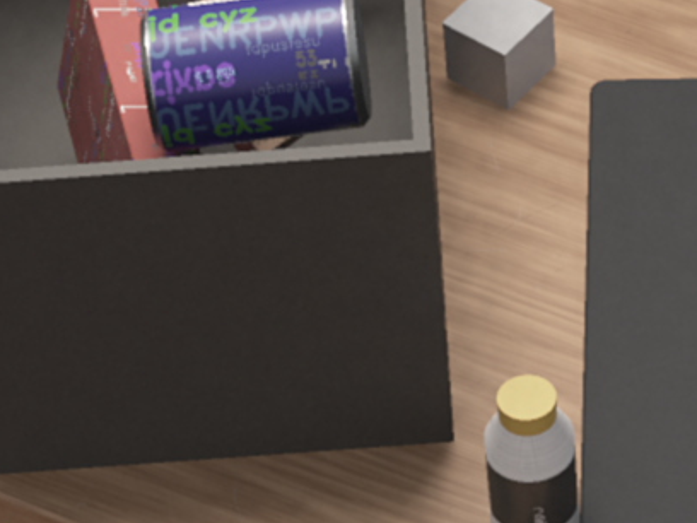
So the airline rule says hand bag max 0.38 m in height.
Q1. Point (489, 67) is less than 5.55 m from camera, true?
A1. Yes

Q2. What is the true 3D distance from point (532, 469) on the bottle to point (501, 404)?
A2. ~0.04 m

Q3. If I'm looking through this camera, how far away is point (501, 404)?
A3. ~3.29 m

